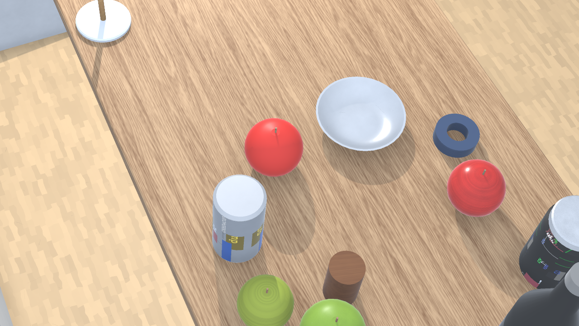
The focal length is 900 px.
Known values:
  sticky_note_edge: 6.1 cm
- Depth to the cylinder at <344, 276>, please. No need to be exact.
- 111 cm
